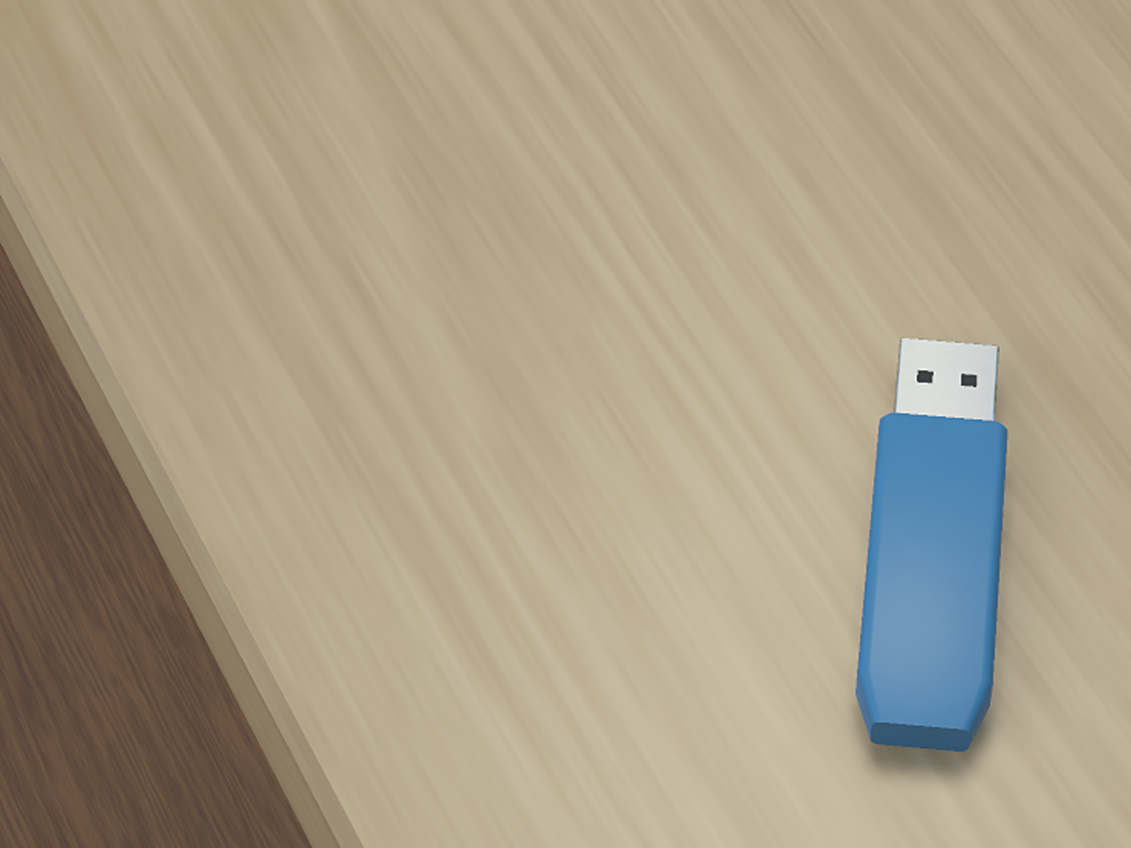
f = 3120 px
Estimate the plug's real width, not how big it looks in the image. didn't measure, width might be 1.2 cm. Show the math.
Depth: about 35.8 cm
Endpoints: (869, 539), (999, 550)
Apparent span = sqrt((999 - 869)^2 + (550 - 539)^2) = 130 px
True span = depth * apparent span / focal length = 35.8 * 130 / 3120 = 1.5 cm
